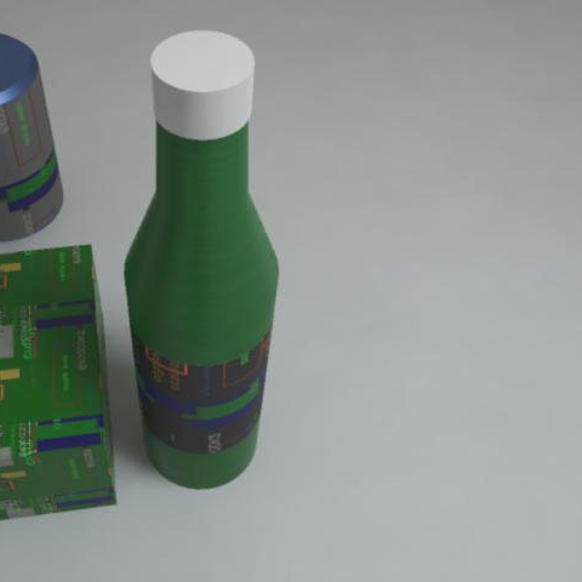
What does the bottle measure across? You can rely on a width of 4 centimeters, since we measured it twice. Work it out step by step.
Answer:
Actual size = 4.0 cm (from the question)
So the width is 4.0 cm.
